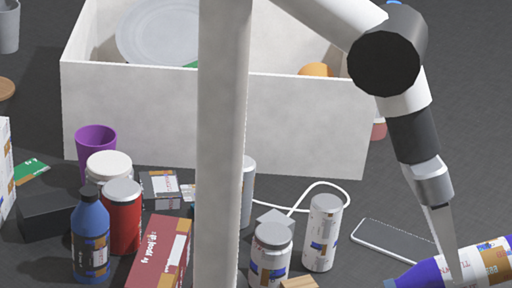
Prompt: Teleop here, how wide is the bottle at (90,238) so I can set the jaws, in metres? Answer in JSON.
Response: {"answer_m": 0.06}

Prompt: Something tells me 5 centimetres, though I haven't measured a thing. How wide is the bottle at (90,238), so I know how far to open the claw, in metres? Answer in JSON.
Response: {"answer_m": 0.06}

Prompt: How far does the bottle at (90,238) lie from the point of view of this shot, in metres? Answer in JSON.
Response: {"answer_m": 1.23}

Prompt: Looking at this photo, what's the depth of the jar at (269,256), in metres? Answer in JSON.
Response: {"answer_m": 1.24}

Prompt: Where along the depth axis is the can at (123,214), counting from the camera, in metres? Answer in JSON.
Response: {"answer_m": 1.3}

